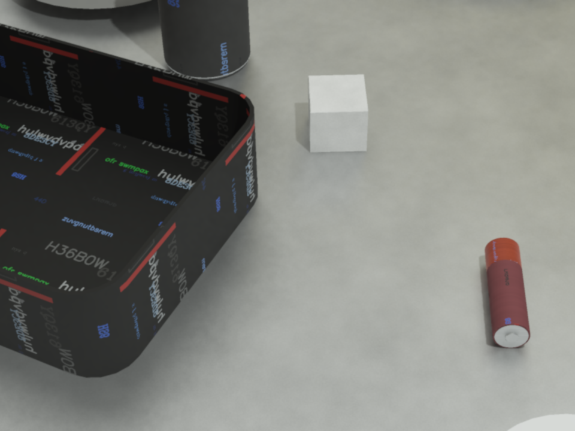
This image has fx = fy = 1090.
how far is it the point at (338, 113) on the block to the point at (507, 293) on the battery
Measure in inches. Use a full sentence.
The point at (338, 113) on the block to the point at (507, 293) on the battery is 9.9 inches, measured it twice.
From the point at (338, 113) on the block to the point at (507, 293) on the battery it is 9.9 inches.
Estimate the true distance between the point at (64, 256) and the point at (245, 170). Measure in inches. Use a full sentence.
The vector from the point at (64, 256) to the point at (245, 170) has a length of 6.8 inches.
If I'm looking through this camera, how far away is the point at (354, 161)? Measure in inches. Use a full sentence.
Measured from the camera, the point at (354, 161) is 40.9 inches away.
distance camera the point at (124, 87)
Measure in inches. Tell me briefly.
The point at (124, 87) is at a depth of 40.4 inches.
